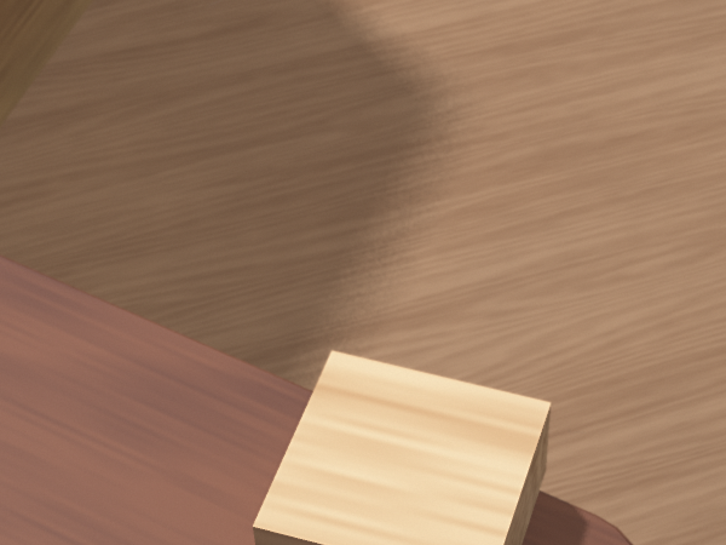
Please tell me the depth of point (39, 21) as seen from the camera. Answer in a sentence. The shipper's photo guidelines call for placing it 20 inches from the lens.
Point (39, 21) has a depth from the camera of 23.4 inches.
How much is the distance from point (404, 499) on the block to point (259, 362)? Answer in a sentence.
Measured point to point, point (404, 499) on the block and point (259, 362) are 9.2 inches apart.
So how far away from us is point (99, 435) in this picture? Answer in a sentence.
The camera sees point (99, 435) at a depth of 12.7 inches.
